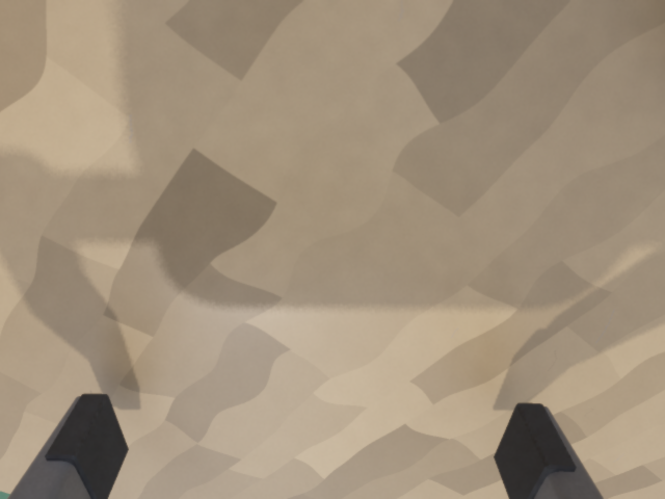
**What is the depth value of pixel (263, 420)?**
0.122 m

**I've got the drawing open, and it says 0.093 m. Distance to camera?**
0.093 m

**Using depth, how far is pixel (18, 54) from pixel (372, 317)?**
0.065 m

